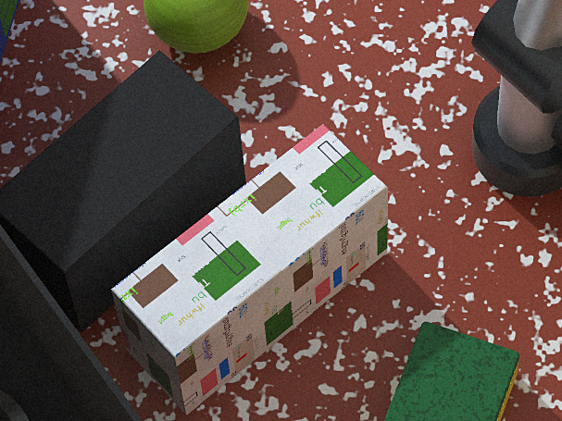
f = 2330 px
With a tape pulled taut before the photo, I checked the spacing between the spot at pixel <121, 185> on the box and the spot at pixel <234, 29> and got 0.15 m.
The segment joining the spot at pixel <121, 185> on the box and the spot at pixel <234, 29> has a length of 0.15 m.
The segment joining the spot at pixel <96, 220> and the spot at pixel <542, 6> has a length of 0.26 m.
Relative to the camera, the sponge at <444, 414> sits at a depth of 1.26 m.
